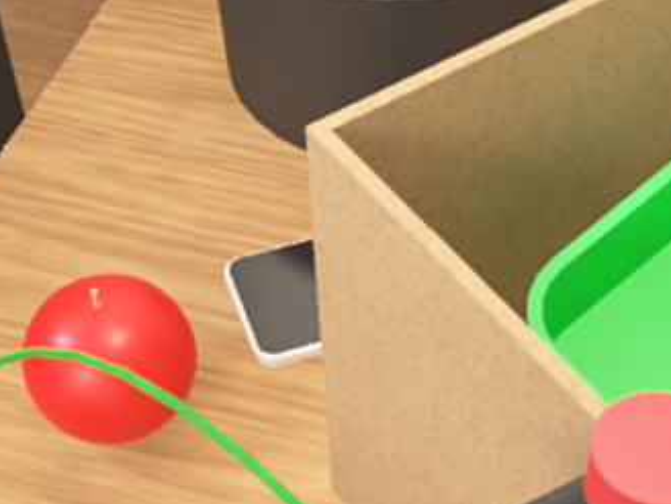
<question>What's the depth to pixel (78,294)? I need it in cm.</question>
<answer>about 67.7 centimeters</answer>
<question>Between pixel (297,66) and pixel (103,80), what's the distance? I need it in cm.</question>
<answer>about 14.5 centimeters</answer>
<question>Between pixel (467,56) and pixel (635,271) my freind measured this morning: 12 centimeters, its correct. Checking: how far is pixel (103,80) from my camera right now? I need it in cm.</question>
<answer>about 86.3 centimeters</answer>
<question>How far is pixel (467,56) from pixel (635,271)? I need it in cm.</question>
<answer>12 centimeters</answer>
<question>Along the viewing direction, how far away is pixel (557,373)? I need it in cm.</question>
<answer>about 43.8 centimeters</answer>
